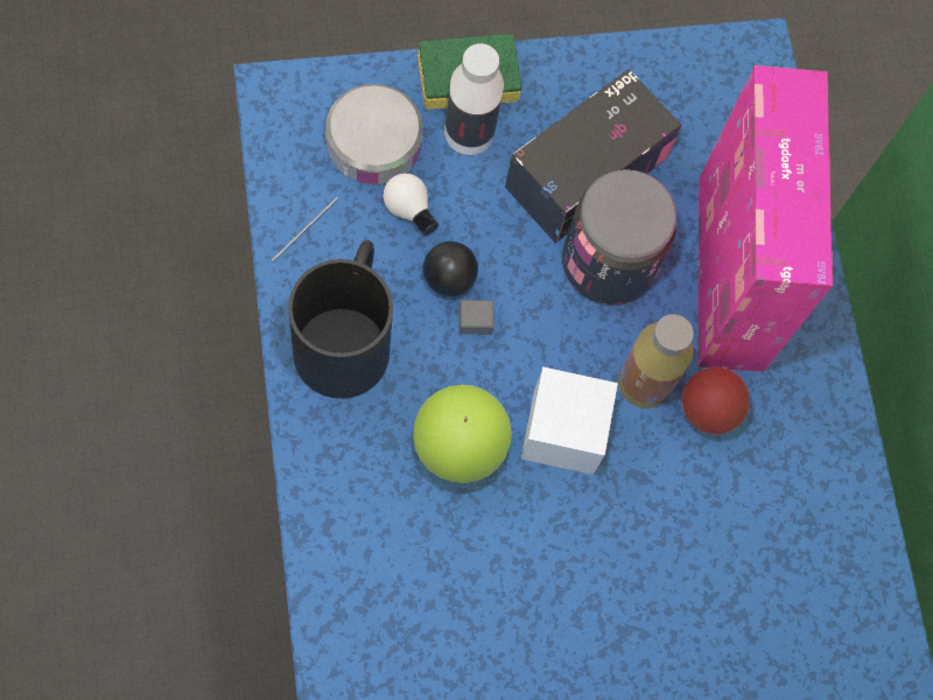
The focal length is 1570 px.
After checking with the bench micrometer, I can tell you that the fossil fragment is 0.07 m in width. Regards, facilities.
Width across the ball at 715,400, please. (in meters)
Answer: I'd say 0.05 m.
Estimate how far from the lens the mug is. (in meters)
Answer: Approximately 1.34 m.
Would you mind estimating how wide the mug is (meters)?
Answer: Maybe 0.09 m.
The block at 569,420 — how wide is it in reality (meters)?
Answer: The block at 569,420: about 0.06 m.
